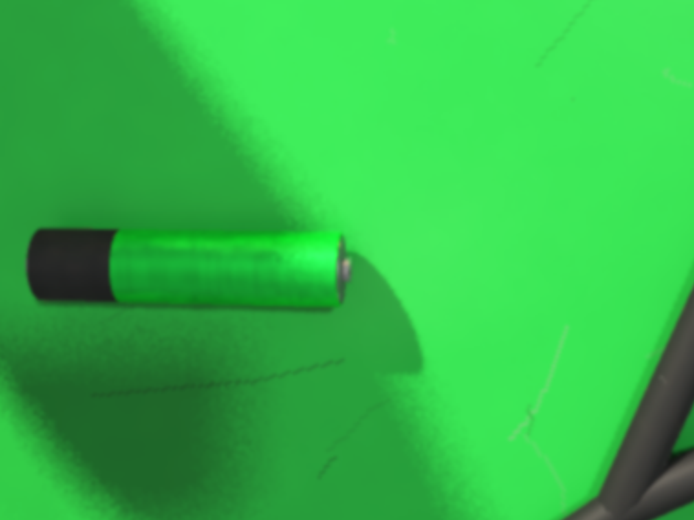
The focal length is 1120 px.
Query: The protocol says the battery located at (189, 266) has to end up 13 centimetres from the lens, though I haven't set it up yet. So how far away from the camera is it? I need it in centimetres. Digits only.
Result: 15.2
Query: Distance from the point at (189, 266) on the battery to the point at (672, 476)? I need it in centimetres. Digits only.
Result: 7.3
